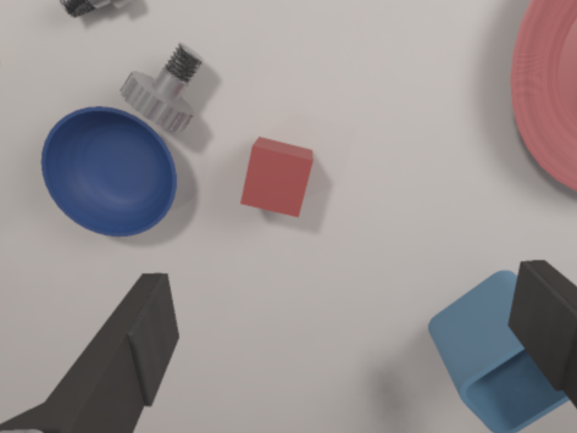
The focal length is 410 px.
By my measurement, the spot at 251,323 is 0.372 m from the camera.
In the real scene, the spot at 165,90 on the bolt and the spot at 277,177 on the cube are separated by 0.093 m, point to point.
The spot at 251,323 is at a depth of 0.372 m.
